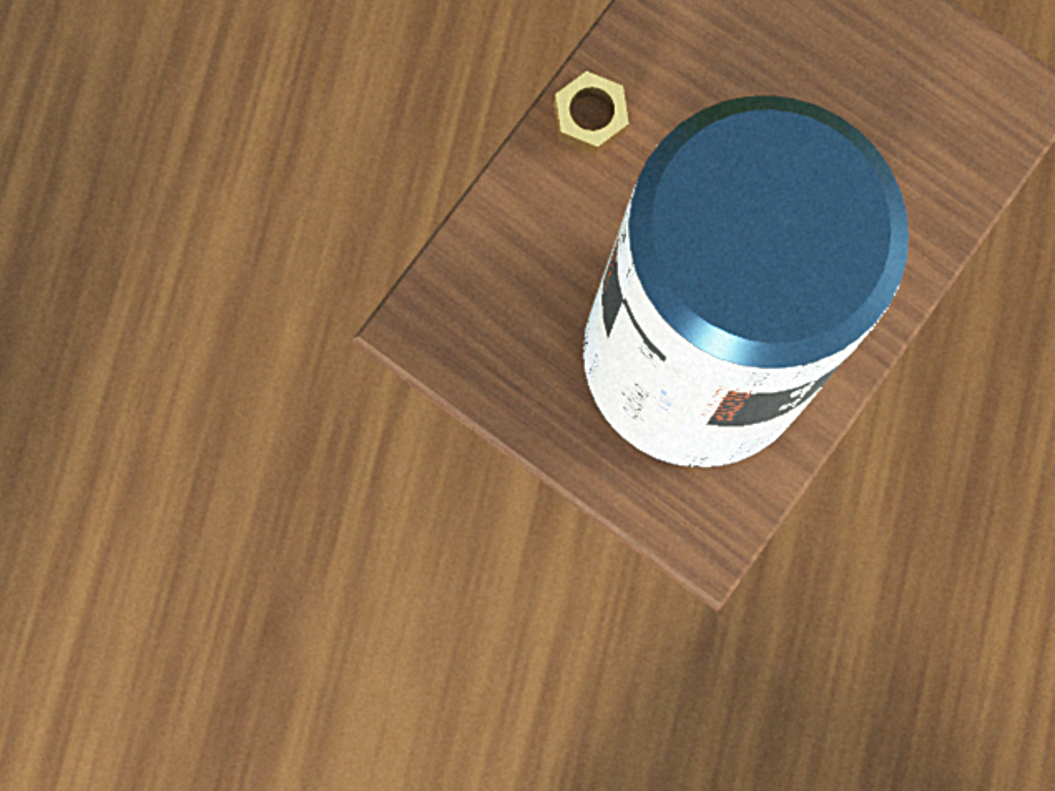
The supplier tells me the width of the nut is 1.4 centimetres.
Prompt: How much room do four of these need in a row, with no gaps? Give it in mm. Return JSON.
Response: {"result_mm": 56}

